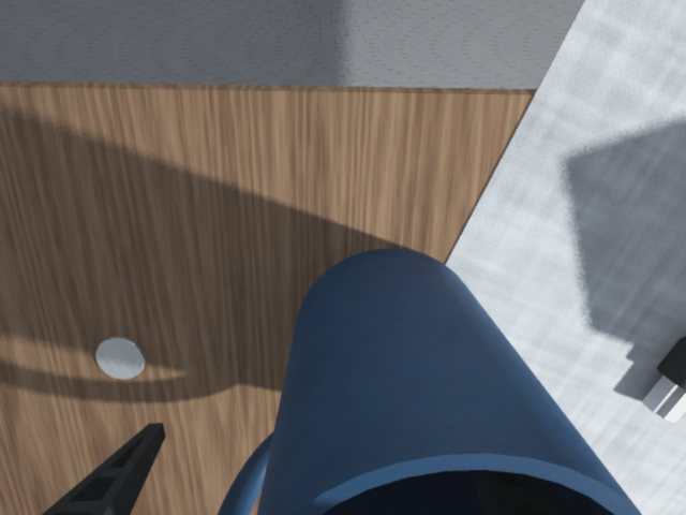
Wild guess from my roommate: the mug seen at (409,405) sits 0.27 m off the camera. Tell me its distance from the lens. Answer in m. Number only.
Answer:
0.071
